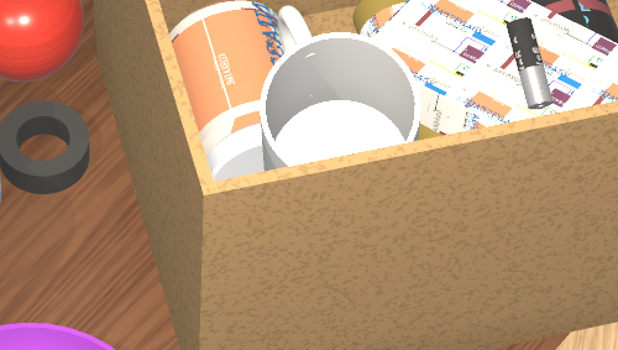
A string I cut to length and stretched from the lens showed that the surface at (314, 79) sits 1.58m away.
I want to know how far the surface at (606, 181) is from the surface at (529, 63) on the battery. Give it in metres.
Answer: Straight line: 0.1m.
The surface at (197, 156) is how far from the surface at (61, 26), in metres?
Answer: Straight line: 0.27m.
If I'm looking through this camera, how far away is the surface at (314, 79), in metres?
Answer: The camera is 1.58m from the surface at (314, 79).
